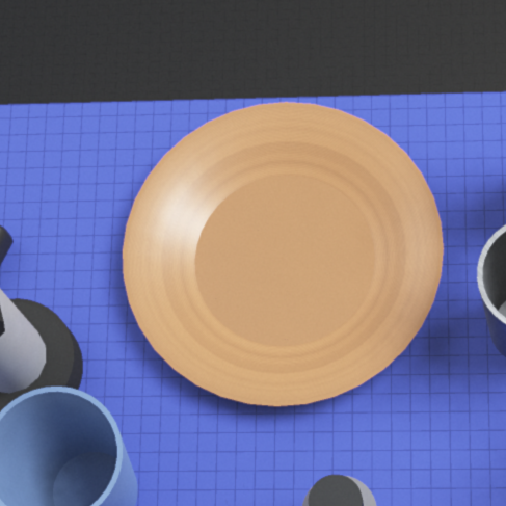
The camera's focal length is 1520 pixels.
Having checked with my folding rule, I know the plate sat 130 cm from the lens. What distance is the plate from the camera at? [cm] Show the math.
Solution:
Distance from the camera ≈ 130.0 cm (given)
There's nothing to calculate: the depth is 130.0 cm.
